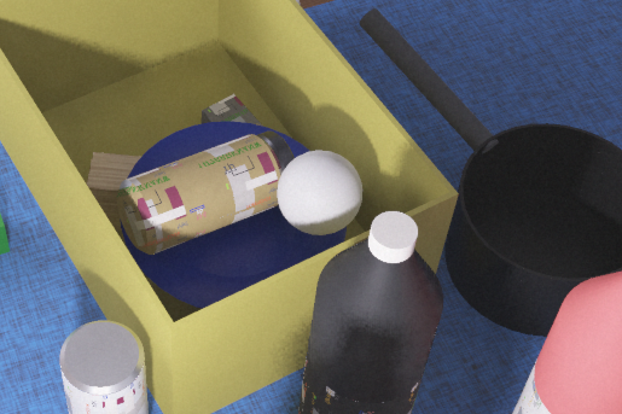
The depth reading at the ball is 1.028 m.
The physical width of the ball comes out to 0.069 m.
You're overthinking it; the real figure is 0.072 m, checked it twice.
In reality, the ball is 0.072 m wide.
